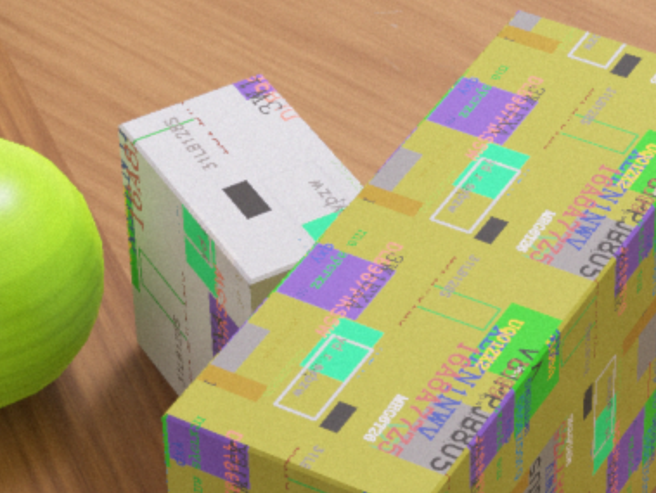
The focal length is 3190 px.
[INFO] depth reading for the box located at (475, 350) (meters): 0.689
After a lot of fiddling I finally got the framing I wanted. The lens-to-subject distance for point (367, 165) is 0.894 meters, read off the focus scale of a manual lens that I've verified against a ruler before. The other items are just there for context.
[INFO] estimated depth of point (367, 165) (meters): 0.894
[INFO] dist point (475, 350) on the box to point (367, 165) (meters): 0.211
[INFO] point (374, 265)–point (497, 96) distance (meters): 0.067
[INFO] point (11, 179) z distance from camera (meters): 0.791
